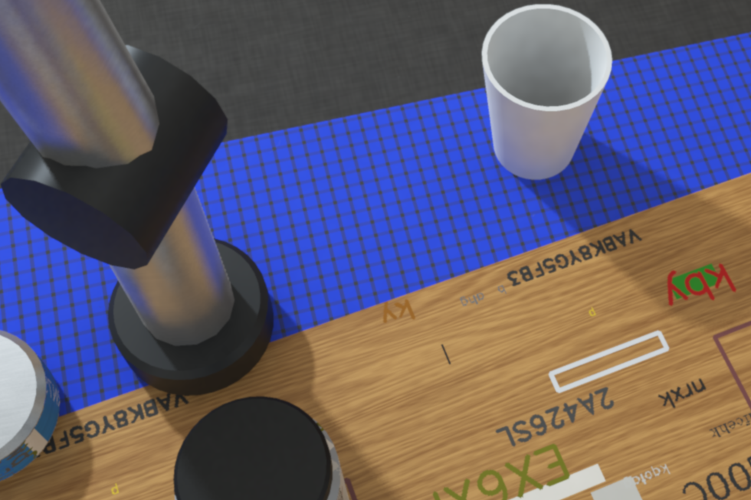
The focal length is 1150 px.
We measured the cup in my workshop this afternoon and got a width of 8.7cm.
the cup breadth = 8.7cm.
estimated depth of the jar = 64.7cm.
